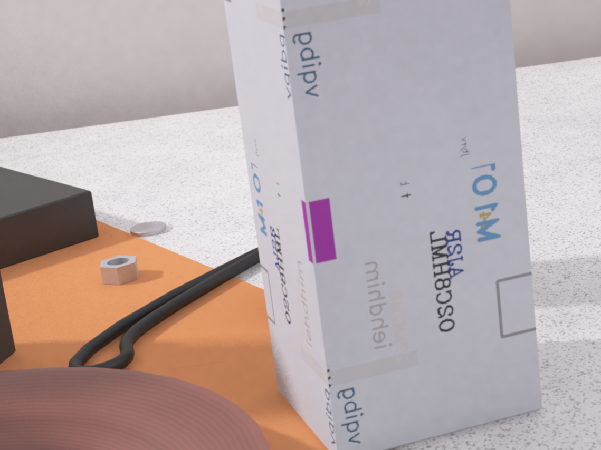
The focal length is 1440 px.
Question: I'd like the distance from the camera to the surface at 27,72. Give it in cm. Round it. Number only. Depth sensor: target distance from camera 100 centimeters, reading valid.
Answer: 100

